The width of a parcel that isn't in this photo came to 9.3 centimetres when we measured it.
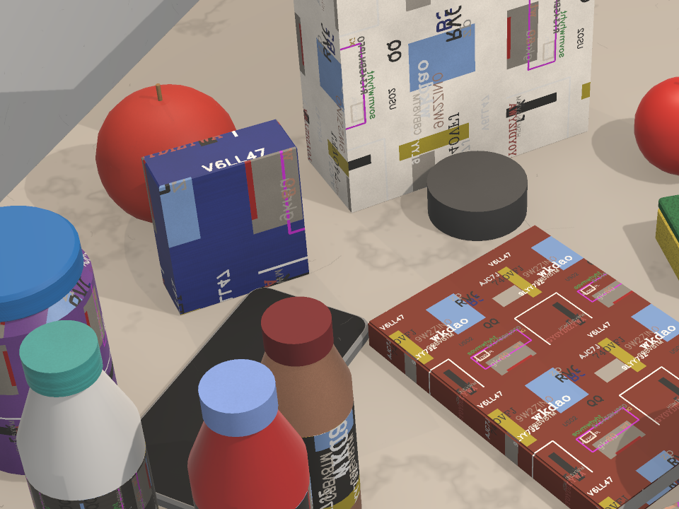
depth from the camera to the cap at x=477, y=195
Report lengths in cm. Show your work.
Physical size ≈ 5.7 cm
Opposite edges: (427, 195), (527, 195)
Size in pixels = 527 - 427 = 100 px
Focal length ≈ 1560 px
Distance from the camera = focal length · physical size / size in pixels = 1560 · 5.7 / 100 = 88.9 cm
